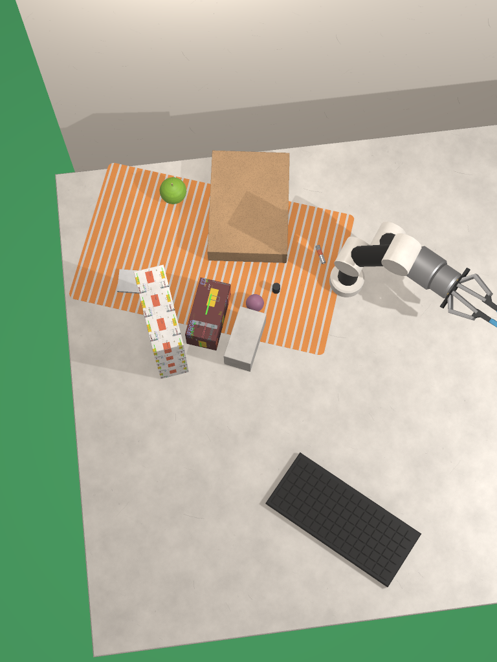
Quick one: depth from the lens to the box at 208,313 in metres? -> 2.23
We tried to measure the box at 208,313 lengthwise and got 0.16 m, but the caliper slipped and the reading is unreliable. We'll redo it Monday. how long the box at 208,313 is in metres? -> 0.15
